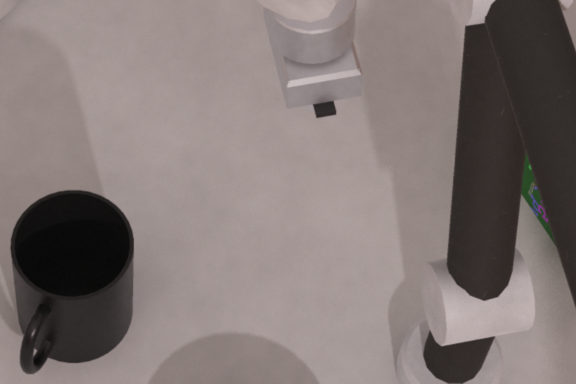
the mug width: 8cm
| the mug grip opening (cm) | 8 |
